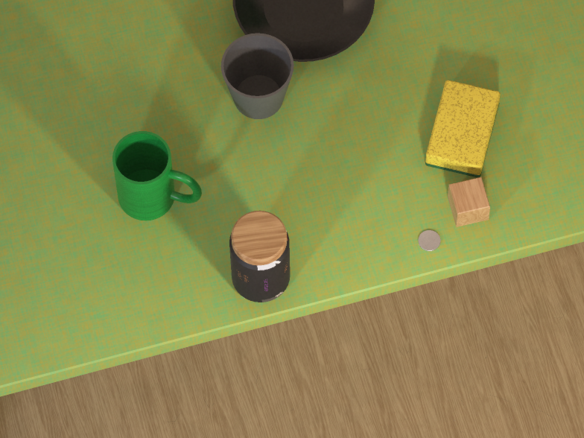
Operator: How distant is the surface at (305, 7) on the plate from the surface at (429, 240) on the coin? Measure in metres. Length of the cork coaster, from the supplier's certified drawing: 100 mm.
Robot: roughly 0.33 meters
